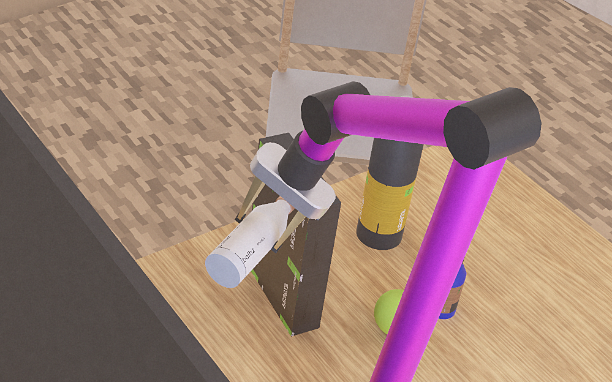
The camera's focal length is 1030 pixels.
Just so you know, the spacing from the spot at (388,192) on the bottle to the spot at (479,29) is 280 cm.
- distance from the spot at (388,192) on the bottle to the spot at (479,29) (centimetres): 280
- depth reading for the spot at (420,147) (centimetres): 181
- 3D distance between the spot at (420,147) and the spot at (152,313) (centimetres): 84
